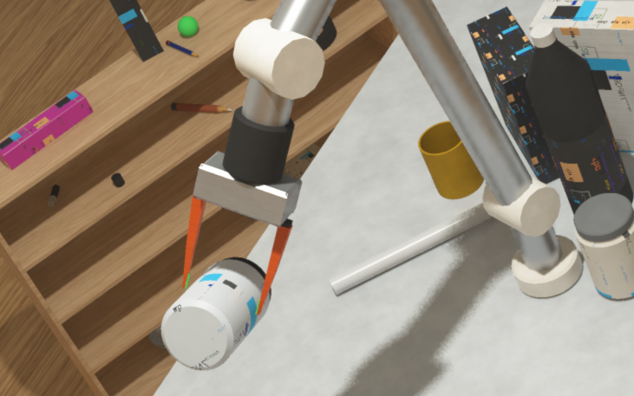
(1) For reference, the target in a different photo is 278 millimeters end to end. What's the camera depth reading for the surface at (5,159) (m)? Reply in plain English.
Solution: About 3.32 meters.
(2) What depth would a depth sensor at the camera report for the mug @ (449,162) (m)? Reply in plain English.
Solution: I'd estimate 2.55 meters.
